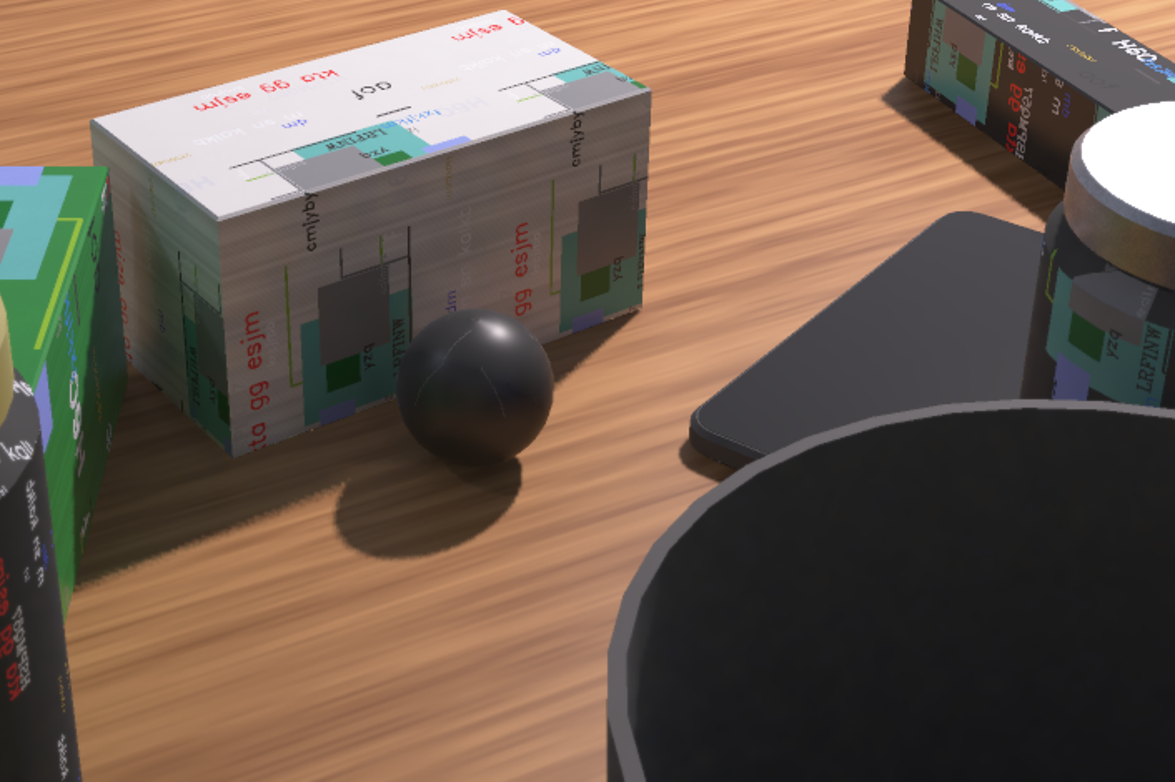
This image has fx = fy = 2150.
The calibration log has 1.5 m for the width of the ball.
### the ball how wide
1.5 m can't be right. It looks like about 1.5 in.

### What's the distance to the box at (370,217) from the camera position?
21.3 in.

